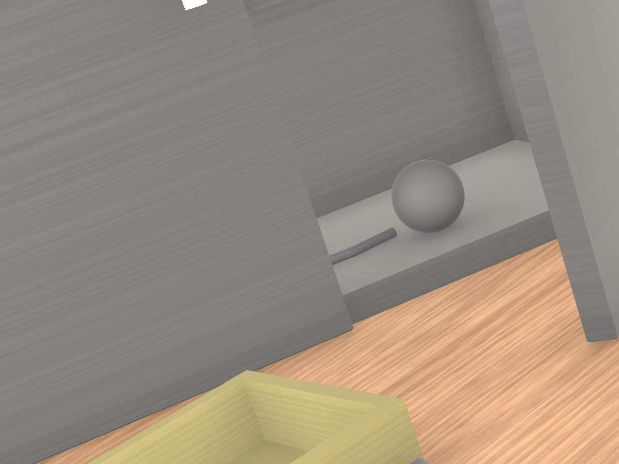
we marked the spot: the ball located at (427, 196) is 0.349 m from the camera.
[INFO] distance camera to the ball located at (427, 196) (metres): 0.349
